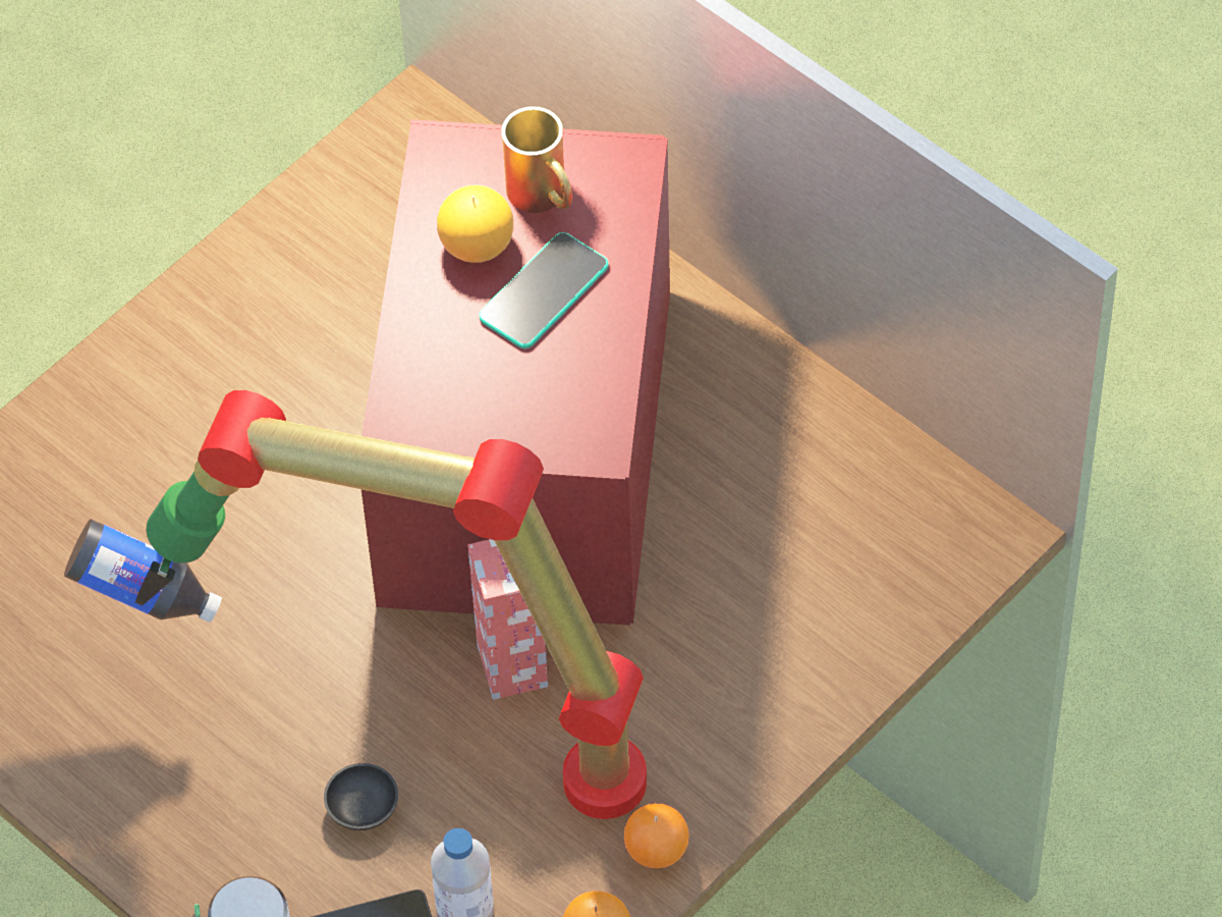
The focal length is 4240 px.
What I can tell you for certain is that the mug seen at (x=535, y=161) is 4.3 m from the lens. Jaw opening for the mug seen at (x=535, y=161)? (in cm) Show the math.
Depth = 430.0 cm (given)
Edges: (504, 164), (563, 155)
Apparent size = √((563 - 504)² + (164 - 155)²) = 60 px
True size = depth × apparent size / focal length = 430.0 × 60 / 4240 = 6.1 cm
